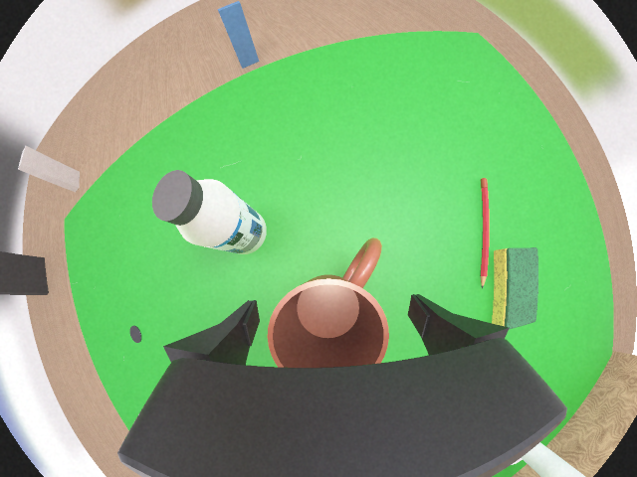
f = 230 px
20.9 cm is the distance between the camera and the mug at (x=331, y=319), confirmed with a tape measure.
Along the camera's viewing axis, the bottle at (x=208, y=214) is 12.5 cm out.
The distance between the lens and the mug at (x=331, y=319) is 20.9 cm.
